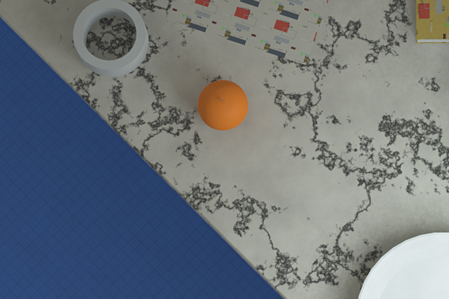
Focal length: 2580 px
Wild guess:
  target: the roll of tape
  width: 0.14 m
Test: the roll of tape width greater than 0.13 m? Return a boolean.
False
